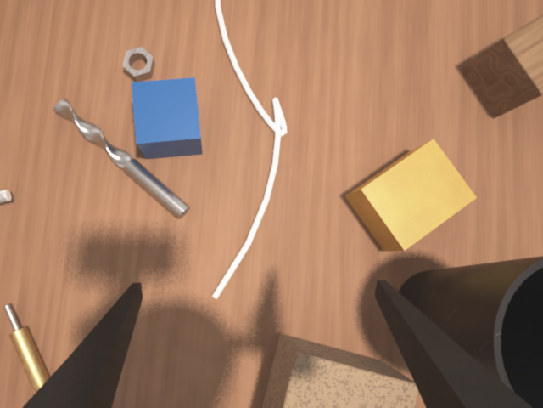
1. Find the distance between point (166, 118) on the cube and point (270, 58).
101 mm
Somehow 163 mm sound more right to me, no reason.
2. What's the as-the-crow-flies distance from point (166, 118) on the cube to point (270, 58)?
101 mm
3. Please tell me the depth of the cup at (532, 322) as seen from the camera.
241 mm
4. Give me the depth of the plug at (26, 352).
235 mm
